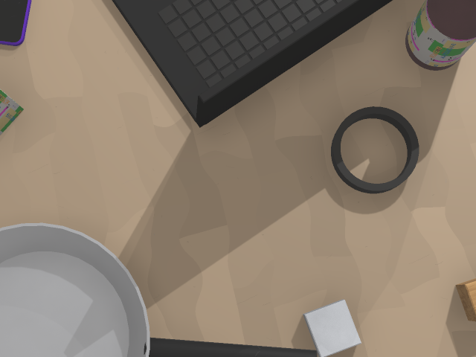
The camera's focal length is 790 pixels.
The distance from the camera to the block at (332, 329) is 815 mm.
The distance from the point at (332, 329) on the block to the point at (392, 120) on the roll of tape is 233 mm.
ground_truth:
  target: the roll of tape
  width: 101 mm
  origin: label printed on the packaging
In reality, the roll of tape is 101 mm wide.
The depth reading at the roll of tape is 936 mm.
